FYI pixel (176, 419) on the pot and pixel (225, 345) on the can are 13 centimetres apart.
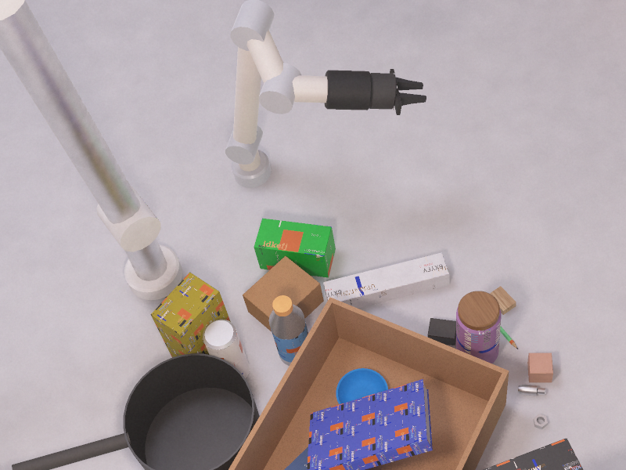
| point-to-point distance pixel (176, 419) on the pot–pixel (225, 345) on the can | 13 centimetres. |
